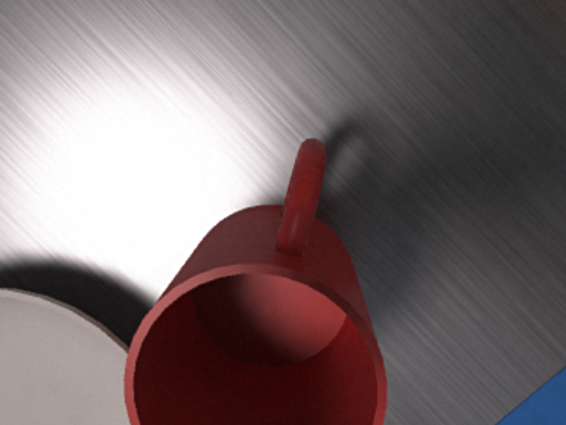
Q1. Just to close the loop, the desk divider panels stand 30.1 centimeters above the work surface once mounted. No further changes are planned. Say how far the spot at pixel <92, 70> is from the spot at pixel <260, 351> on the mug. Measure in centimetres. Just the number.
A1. 15.4

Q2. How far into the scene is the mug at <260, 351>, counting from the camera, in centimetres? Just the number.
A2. 31.6

